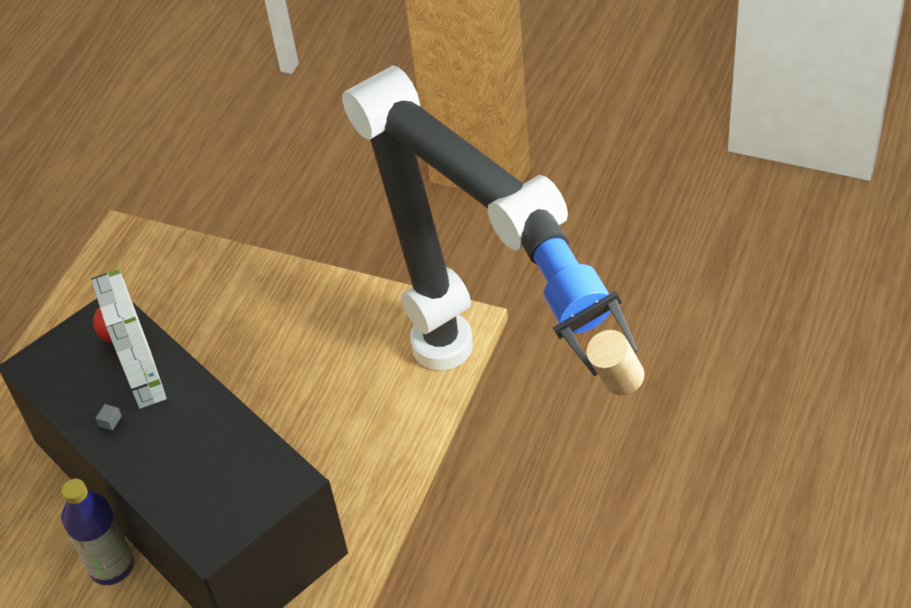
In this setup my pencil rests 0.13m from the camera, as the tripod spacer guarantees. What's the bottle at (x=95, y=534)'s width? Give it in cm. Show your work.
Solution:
Depth ≈ 203.4 cm
Edges: (72, 542), (116, 520)
Size in the image = √((116 - 72)² + (542 - 520)²) = 49 px
Focal length ≈ 1540 px
True size = depth · size in the image / focal length = 203.4 · 49 / 1540 = 6.5 cm
